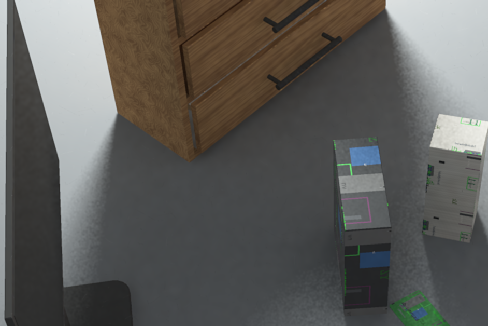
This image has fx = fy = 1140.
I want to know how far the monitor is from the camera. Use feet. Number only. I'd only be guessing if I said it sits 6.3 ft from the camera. 4.6
